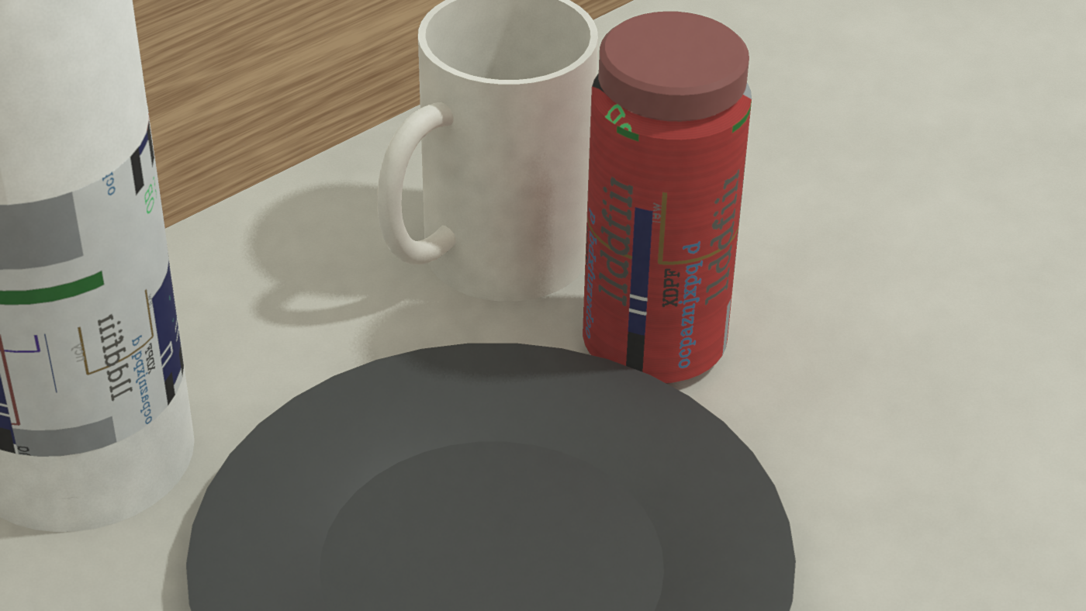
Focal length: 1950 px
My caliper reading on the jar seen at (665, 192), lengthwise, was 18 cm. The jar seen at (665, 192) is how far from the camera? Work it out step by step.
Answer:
True size = 18.0 cm (your figure)
Edges: (643, 371), (679, 12)
Apparent size = sqrt((679 - 643)**2 + (371 - 12)**2) = 361 px
Depth = focal length * true size / apparent size = 1950 * 18.0 / 361 = 97.2 cm
